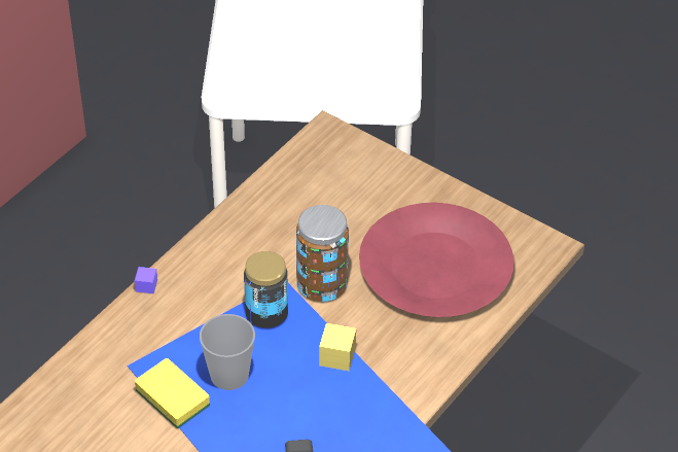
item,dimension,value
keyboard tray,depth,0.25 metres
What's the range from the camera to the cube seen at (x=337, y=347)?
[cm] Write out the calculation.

Physical size ≈ 5.3 cm
Edges: (320, 344), (354, 350)
Size in the image = sqrt((354 - 320)^2 + (350 - 344)^2) = 35 px
Focal length ≈ 1710 px
Depth = focal length * physical size / size in the image = 1710 * 5.3 / 35 = 258.9 cm
